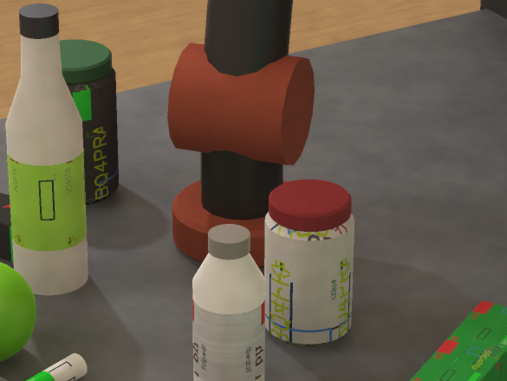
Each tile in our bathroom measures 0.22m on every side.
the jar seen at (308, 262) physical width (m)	0.07
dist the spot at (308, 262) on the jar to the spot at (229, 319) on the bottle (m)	0.1
